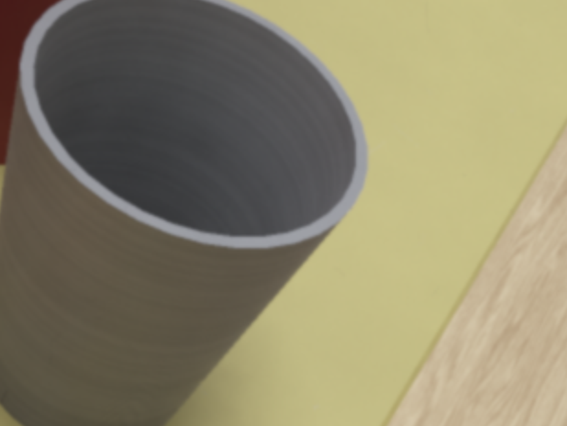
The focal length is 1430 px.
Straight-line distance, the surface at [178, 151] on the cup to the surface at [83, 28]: 5 cm.
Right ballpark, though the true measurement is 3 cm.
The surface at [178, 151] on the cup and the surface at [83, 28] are 3 cm apart.
